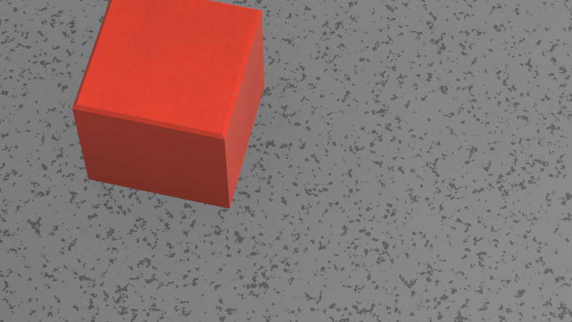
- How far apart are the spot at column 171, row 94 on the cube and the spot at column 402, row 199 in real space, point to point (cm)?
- 6cm
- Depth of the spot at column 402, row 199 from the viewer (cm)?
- 36.7cm
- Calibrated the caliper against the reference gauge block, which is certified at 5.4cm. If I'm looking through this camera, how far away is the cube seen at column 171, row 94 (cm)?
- 34.2cm
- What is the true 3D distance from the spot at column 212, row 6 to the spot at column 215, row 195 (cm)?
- 4.2cm
